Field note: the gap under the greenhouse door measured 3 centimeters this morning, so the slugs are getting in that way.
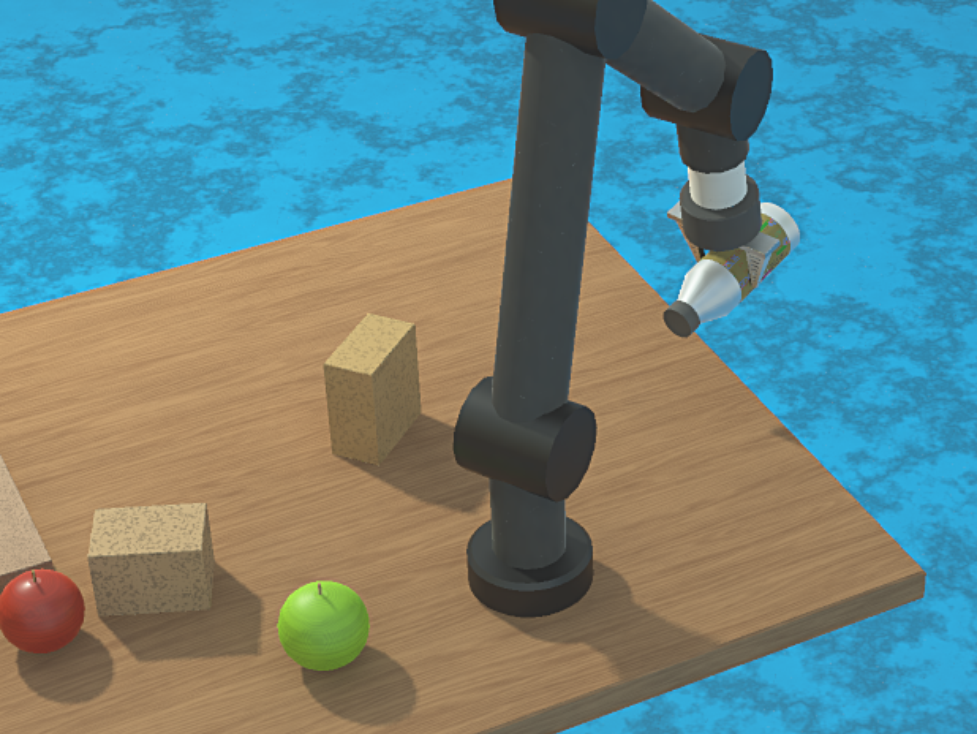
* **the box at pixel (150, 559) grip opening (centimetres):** 9
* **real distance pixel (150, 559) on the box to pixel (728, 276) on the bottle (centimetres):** 54
